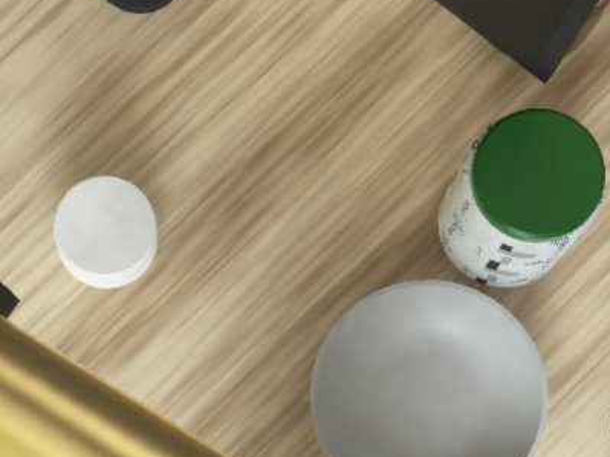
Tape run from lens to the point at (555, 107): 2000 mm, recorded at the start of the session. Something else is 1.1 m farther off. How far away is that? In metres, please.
3.1
